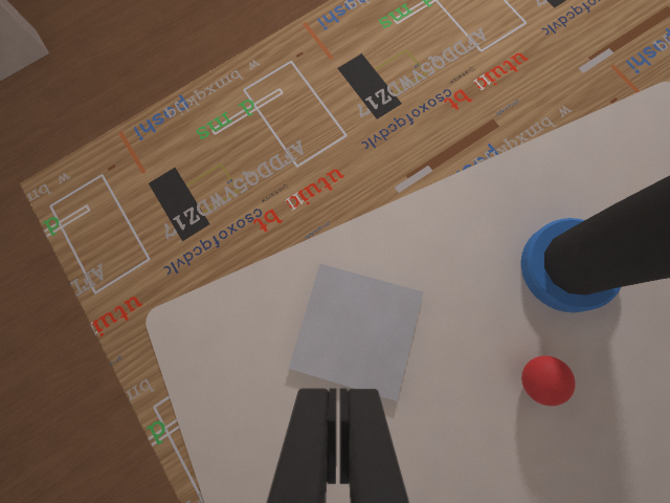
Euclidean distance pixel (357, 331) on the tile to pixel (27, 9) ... 165.4 cm
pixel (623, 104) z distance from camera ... 46.9 cm
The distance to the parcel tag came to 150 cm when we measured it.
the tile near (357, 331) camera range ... 42 cm
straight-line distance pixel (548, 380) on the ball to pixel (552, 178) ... 20.8 cm
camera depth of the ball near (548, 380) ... 36.8 cm
